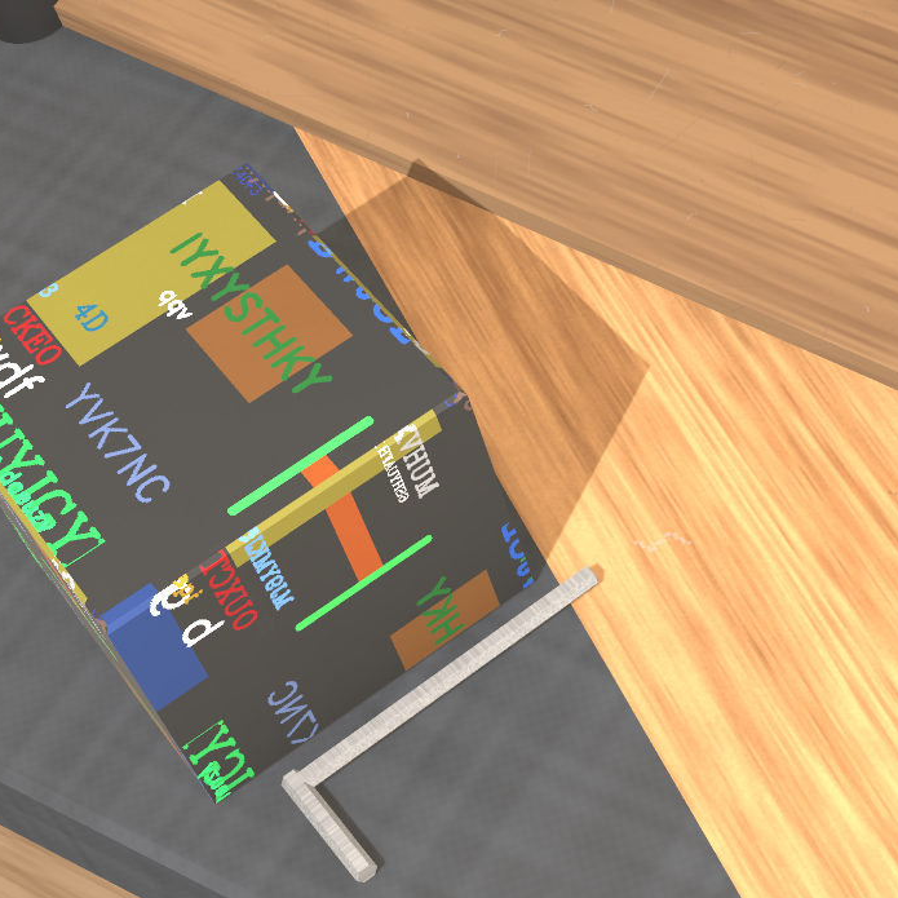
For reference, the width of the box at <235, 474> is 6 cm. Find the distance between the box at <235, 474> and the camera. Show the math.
Physical span = 6.0 cm, as given
Edges: (59, 591), (417, 341)
Span in the image = sqrt((417 - 59)^2 + (591 - 341)^2) = 437 px
Focal length ≈ 2390 px
Depth = focal length * physical span / span in the image = 2390 * 6.0 / 437 = 32.8 cm
